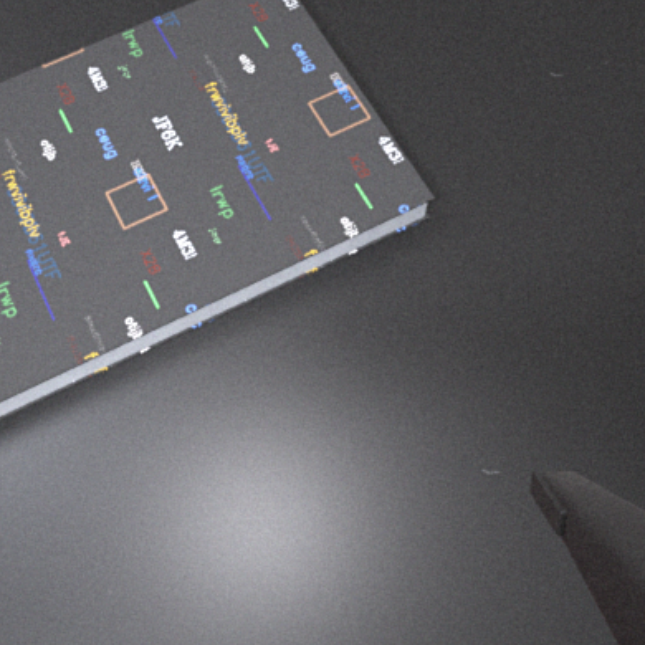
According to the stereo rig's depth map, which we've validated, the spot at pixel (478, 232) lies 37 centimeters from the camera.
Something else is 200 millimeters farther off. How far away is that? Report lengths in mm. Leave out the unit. 570
